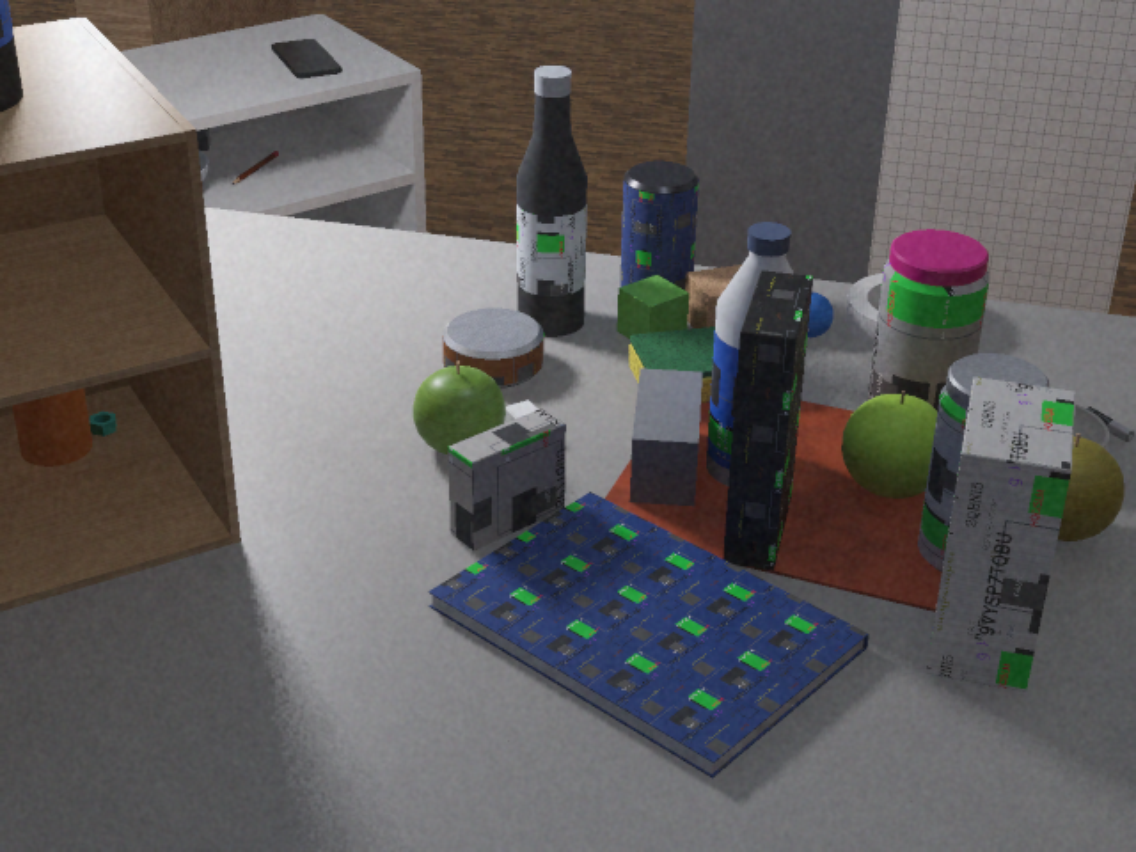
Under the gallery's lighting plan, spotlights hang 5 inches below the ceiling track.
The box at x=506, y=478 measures 4 inches across.
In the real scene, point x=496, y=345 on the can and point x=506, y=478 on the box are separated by 9 inches, point to point.
